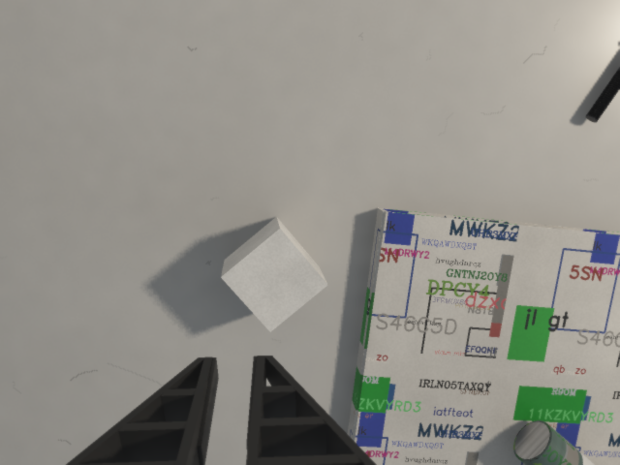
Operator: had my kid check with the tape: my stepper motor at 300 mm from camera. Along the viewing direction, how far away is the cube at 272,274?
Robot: 192 mm
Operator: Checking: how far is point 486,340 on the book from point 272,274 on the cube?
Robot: 93 mm
